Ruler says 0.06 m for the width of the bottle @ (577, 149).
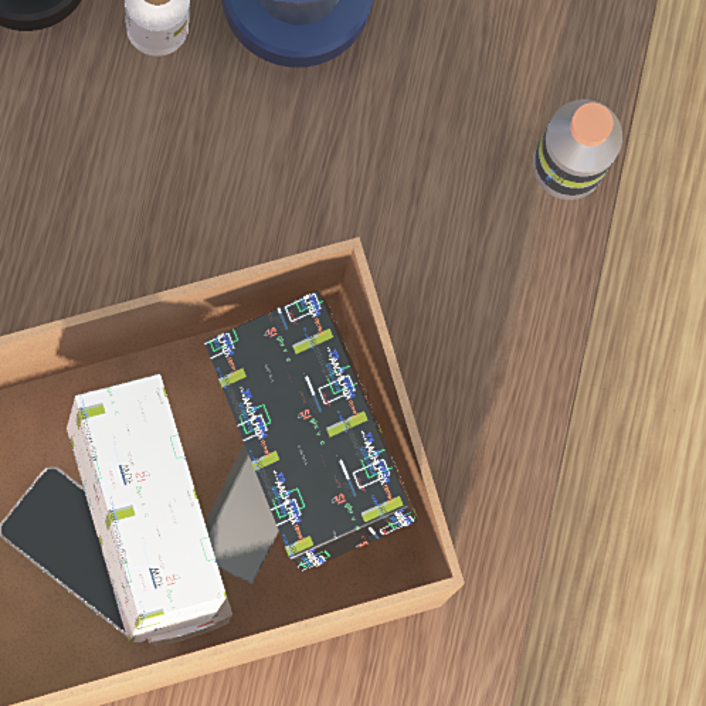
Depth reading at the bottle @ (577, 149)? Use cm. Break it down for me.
True size ≈ 6.0 cm (given)
Edge pixels: (544, 131), (608, 167)
Size in the image = √((608 - 544)² + (167 - 131)²) = 73 px
Focal length ≈ 2790 px
Depth = focal length · true size / size in the image = 2790 · 6.0 / 73 = 229.3 cm
